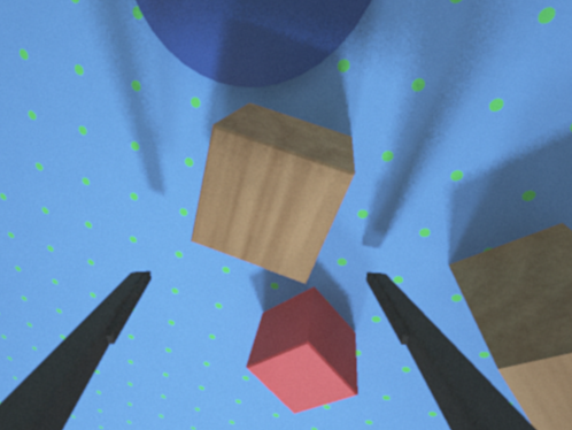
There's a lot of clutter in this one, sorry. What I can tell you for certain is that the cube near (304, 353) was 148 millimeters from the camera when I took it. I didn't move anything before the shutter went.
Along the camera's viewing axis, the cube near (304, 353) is 148 millimeters out.
